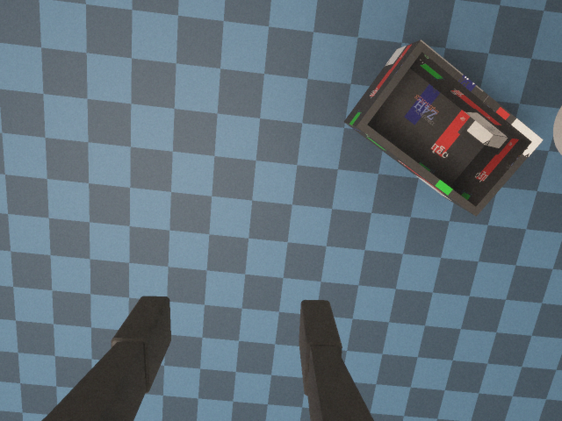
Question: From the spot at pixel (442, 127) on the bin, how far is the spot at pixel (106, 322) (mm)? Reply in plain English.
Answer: The distance is about 465 mm.

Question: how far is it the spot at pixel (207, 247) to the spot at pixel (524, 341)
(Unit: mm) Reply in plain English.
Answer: approx 425 mm

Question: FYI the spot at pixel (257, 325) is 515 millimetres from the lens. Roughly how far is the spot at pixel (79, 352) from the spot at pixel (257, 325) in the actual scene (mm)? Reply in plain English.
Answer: It comes to 234 mm.

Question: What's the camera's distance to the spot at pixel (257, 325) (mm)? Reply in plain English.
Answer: It's 515 mm away.

